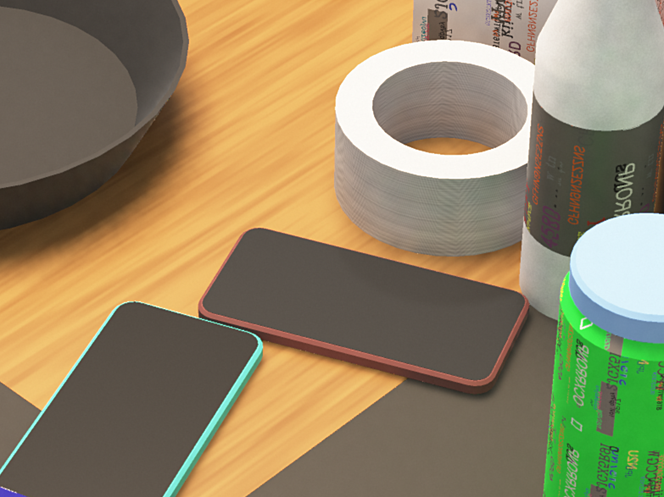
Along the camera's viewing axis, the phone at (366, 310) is 51.9 inches out.
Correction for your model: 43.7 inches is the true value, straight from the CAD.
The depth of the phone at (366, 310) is 43.7 inches.
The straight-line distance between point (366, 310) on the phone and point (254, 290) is 1.8 inches.
